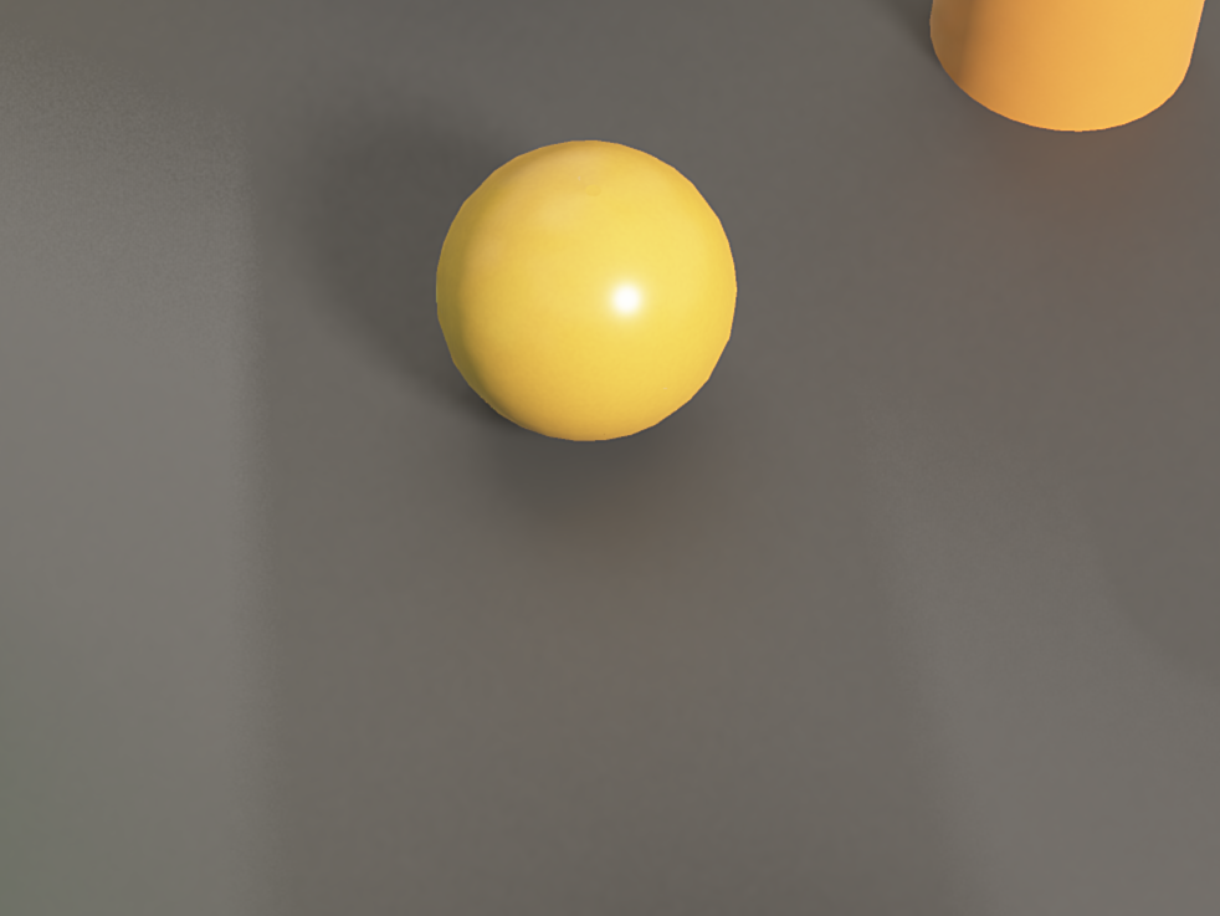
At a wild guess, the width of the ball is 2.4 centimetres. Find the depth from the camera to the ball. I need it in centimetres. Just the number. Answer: 55
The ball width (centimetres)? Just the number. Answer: 4.2
